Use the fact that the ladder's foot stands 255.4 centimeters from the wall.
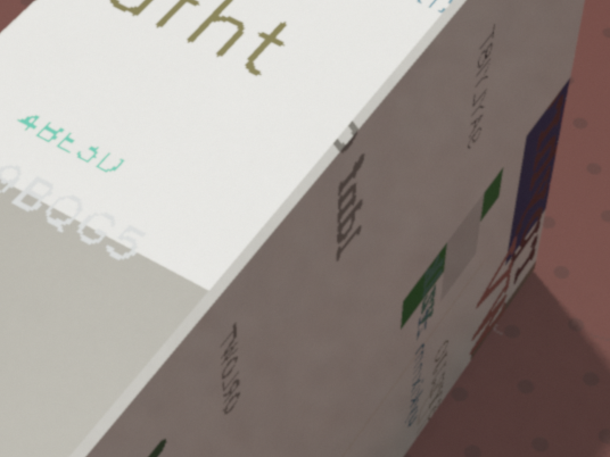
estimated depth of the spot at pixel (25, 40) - 17.4 centimeters
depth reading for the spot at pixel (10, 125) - 16.7 centimeters
